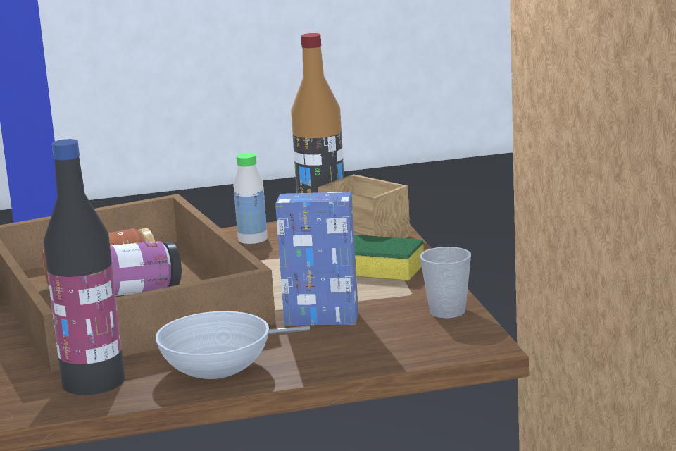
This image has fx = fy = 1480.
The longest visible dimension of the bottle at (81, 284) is 0.31 m.
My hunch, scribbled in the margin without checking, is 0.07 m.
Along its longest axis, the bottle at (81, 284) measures 0.31 m.
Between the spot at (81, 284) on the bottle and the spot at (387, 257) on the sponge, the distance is 0.5 m.
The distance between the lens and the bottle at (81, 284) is 1.72 m.
